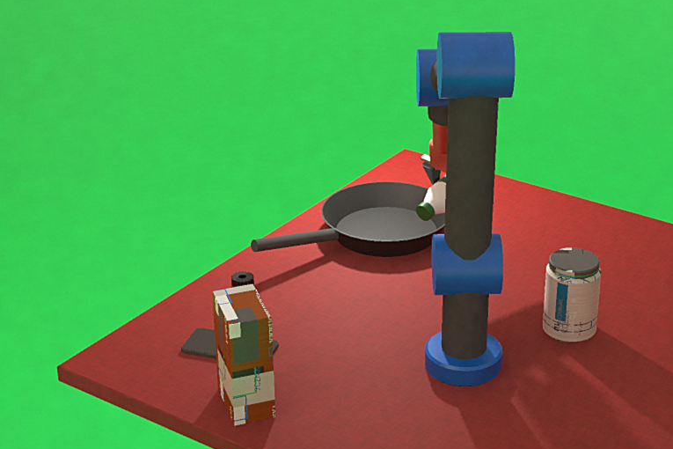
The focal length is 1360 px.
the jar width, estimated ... 0.08 m
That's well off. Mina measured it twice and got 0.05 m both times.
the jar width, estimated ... 0.05 m
